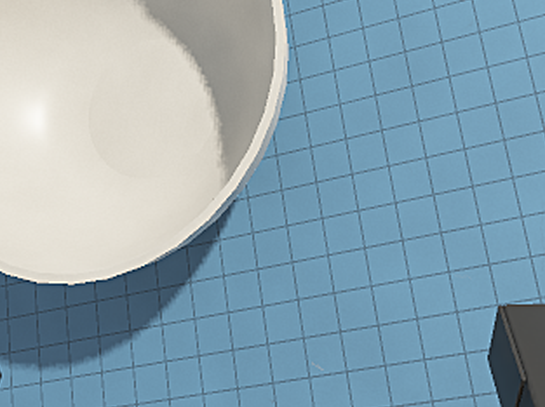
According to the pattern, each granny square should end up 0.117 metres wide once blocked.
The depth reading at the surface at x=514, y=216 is 0.231 metres.
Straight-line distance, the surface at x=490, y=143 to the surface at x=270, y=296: 0.092 metres.
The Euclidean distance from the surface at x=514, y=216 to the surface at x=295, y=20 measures 0.109 metres.
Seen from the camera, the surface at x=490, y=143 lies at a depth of 0.238 metres.
